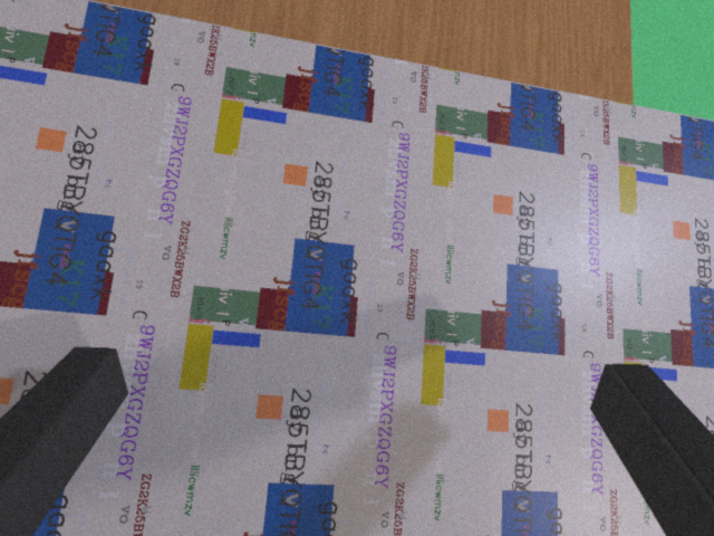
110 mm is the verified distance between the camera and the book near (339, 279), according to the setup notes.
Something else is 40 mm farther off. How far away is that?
150 mm
